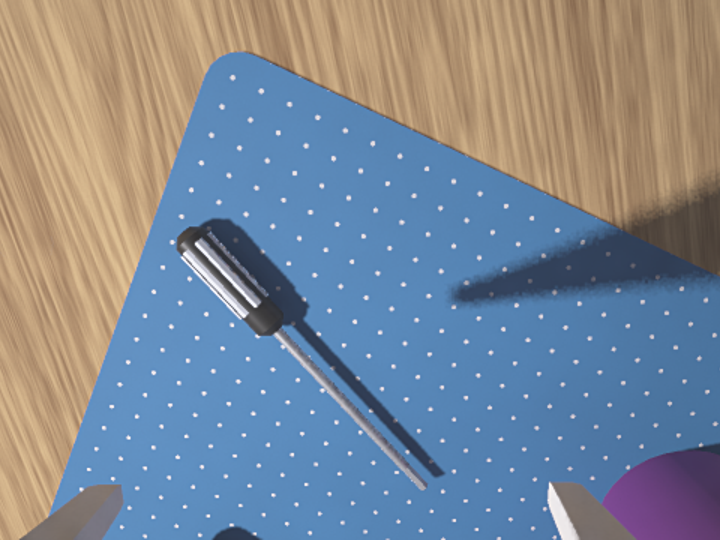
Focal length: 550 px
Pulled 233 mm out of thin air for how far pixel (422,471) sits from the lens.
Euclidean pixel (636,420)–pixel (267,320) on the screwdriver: 126 mm
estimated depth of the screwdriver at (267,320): 166 mm
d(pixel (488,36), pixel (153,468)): 177 mm
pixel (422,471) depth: 187 mm
